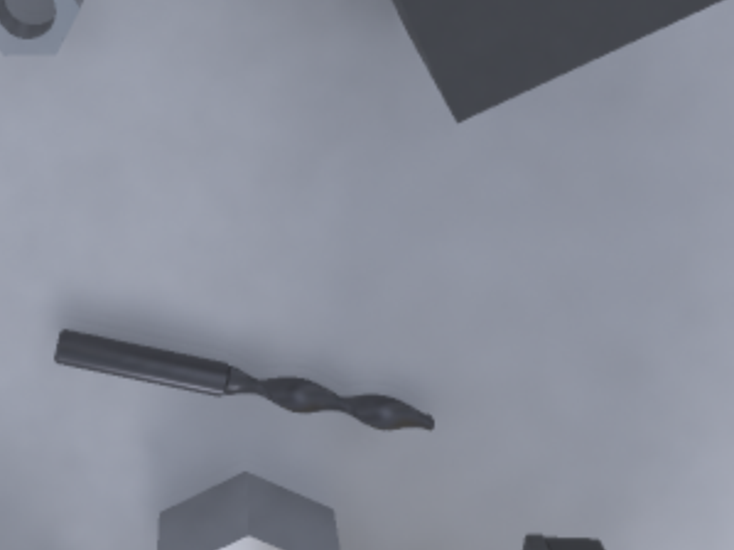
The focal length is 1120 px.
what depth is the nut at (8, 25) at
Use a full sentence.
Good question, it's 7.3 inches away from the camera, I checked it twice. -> The depth at the nut at (8, 25) is 7.3 inches.
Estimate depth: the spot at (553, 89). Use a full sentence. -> Along the camera's viewing axis, the spot at (553, 89) is 8.3 inches out.
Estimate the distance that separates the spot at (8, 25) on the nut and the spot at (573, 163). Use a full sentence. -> The 3D distance between the spot at (8, 25) on the nut and the spot at (573, 163) comes to 4.2 inches.
